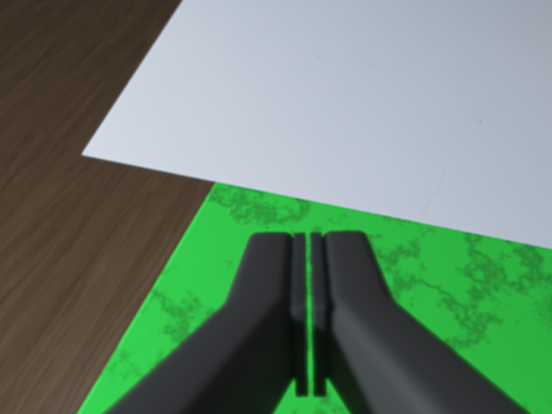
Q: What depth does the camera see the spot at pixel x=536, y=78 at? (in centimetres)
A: about 22.4 cm
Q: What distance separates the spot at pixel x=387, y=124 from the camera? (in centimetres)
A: about 21.2 cm
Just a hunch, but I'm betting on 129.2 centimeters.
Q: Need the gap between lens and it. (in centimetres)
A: about 21.2 cm
